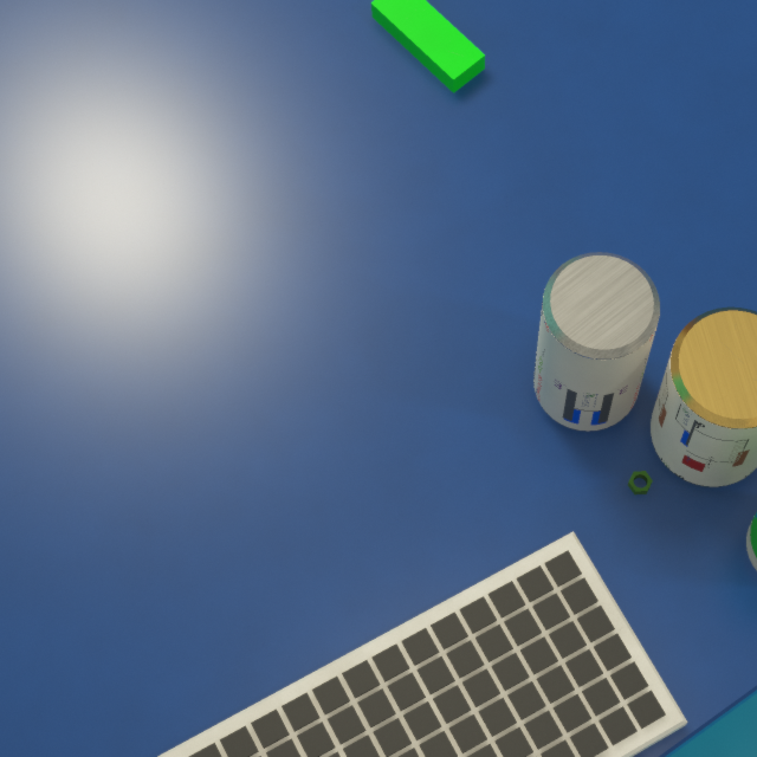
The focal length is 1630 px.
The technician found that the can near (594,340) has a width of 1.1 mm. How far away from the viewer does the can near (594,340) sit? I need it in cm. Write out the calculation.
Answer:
1.1 mm can't be right, so I'll go by the picture.
Actual size ~ 6.4 cm
Edge pixels: (540, 328), (649, 355)
Size in the image = sqrt((649 - 540)**2 + (355 - 328)**2) = 112 px
Depth = focal length * actual size / size in the image = 1630 * 6.4 / 112 = 93.1 cm
